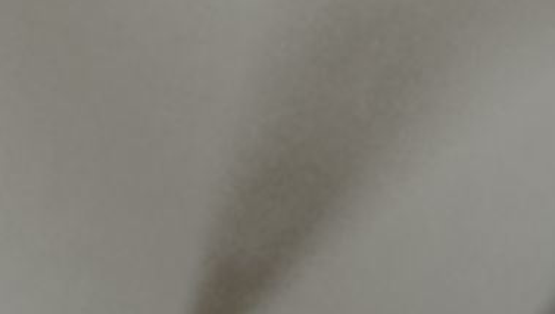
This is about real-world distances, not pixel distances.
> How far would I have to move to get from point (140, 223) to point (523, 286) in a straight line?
0.082 metres
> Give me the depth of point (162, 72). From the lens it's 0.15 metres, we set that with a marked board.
0.15 metres
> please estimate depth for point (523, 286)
0.159 metres
